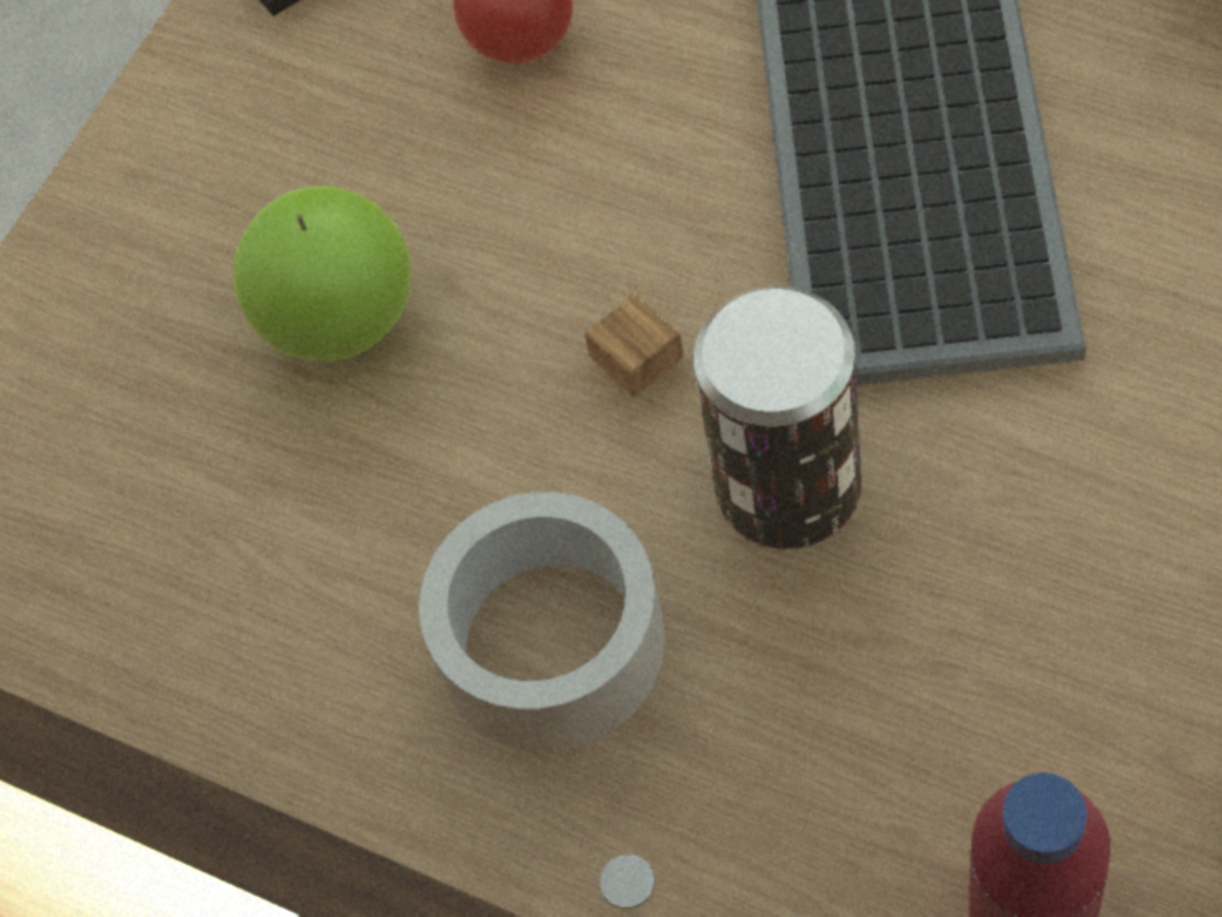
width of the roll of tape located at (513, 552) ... 9.8 centimetres
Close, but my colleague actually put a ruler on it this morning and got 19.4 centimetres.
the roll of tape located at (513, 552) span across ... 19.4 centimetres
